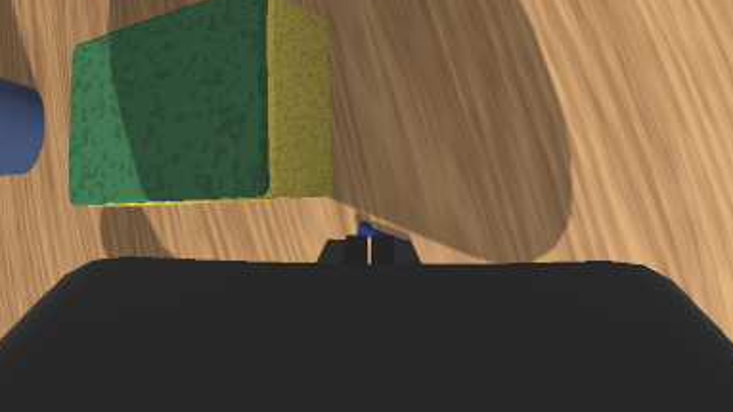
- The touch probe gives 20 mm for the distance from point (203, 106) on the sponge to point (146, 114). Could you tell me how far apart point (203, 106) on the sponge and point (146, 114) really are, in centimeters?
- 2 cm
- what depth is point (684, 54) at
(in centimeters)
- approximately 10.9 cm
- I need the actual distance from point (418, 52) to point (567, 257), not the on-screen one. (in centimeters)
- approximately 5.9 cm
